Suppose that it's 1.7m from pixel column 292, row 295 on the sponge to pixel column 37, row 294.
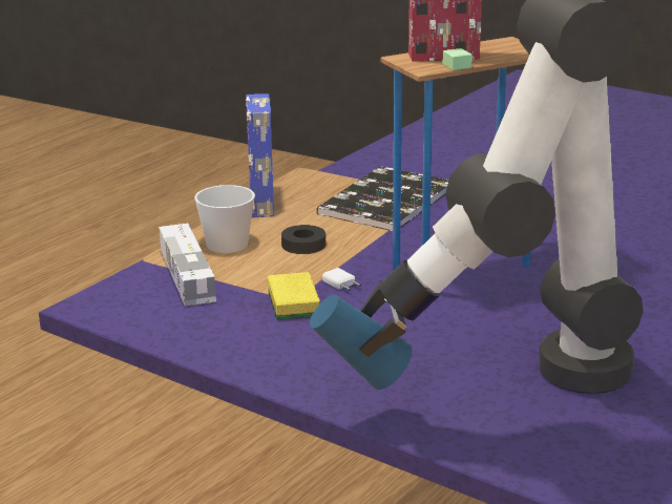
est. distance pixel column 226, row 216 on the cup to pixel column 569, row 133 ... 0.5m
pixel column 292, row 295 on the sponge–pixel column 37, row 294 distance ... 1.7m
